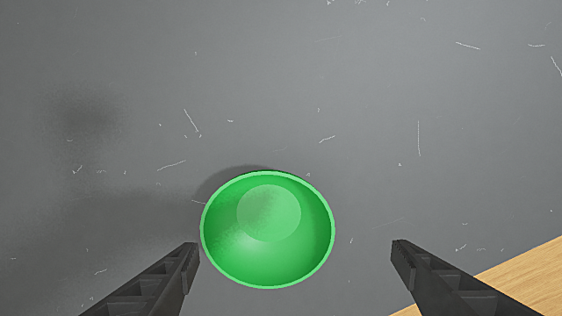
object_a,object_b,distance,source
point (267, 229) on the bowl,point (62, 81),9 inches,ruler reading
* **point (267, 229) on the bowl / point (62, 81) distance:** 9 inches.
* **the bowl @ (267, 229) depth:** 12 inches.
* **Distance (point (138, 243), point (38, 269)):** 5 inches.
